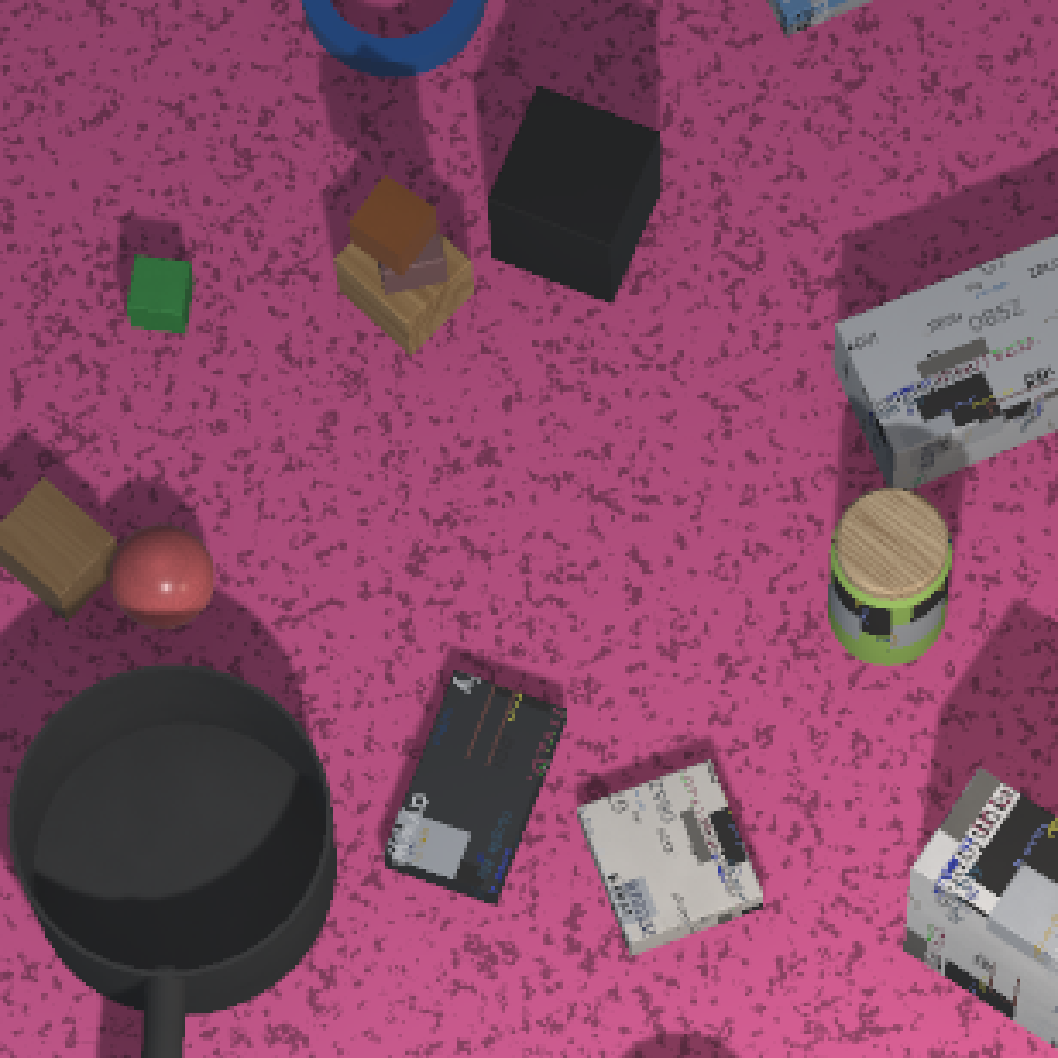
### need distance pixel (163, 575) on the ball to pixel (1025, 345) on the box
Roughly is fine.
About 48 centimetres

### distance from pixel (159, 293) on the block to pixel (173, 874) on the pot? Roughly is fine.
About 32 centimetres

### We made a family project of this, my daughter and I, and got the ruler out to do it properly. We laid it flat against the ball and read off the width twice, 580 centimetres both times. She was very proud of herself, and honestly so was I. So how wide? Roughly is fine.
580 centimetres can't be right. It looks like about 5 centimetres.

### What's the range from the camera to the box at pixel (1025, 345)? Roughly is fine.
About 390 centimetres

